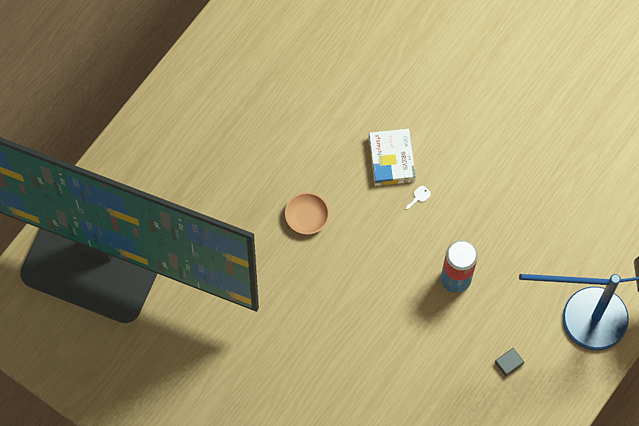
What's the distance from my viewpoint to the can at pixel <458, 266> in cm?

approximately 322 centimeters

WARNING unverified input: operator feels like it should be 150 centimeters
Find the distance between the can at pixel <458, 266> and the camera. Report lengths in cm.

approximately 322 centimeters

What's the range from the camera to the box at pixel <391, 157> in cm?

approximately 340 centimeters

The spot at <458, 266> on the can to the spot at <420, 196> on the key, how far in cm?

approximately 22 centimeters

